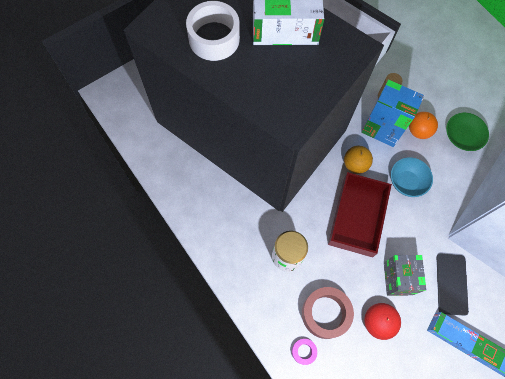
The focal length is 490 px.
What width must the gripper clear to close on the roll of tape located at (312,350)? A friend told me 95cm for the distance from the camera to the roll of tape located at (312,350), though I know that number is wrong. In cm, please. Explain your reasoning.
Depth ≈ 109.6 cm
Edge pixels: (292, 351), (317, 351)
Apparent size = 317 − 292 = 25 px
Physical size = depth × apparent size / focal length = 109.6 × 25 / 490 = 5.6 cm
